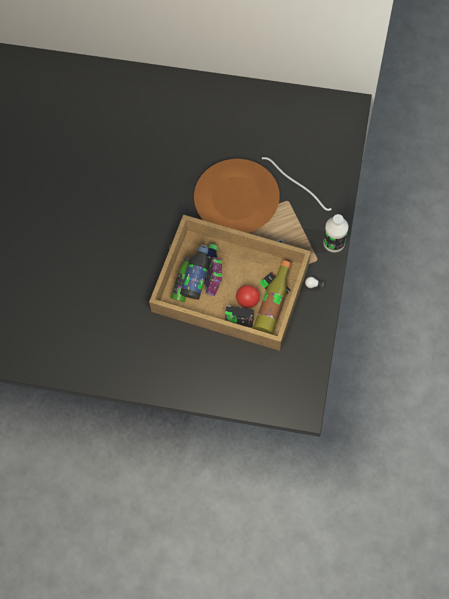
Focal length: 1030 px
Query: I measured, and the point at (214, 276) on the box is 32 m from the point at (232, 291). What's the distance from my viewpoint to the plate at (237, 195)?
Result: 3.22 m.
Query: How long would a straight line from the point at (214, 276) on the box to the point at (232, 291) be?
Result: I think there's been a mix-up: it looks like 0.15 m, not 32 m.
